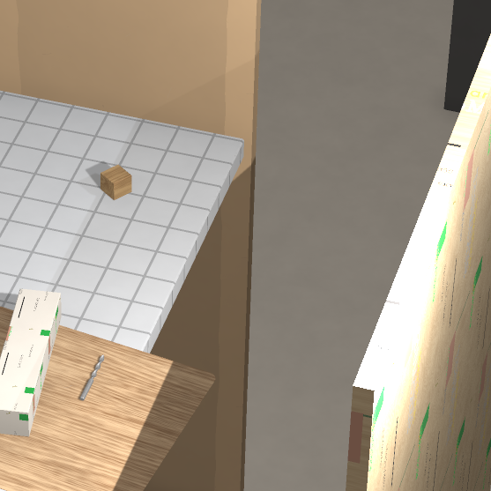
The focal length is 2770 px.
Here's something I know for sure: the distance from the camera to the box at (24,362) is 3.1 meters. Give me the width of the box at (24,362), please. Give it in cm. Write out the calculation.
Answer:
Distance from the camera: about 310.0 cm (from the question)
Endpoints: (1, 356), (47, 368)
Apparent span = sqrt((47 - 1)^2 + (368 - 356)^2) = 48 px
True span = distance from the camera * apparent span / focal length = 310.0 * 48 / 2770 = 5.4 cm
